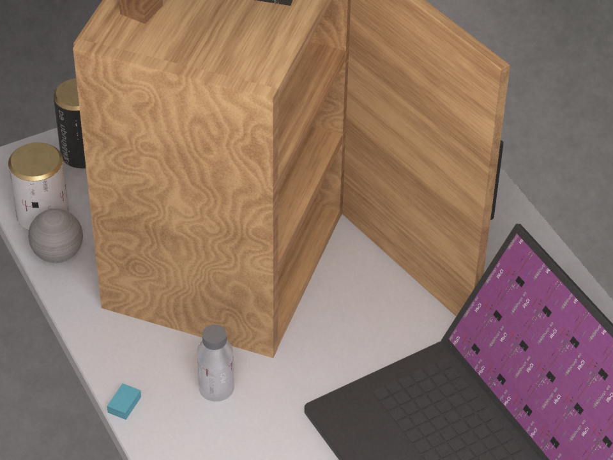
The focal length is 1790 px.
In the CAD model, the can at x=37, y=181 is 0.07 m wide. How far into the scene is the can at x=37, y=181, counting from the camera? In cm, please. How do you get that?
True size = 7.0 cm (as stated)
Edge pixels: (12, 189), (65, 181)
Apparent size = √((65 − 12)² + (189 − 181)²) = 54 px
Distance from the camera = focal length × true size ÷ apparent size = 1790 × 7.0 ÷ 54 = 232.0 cm
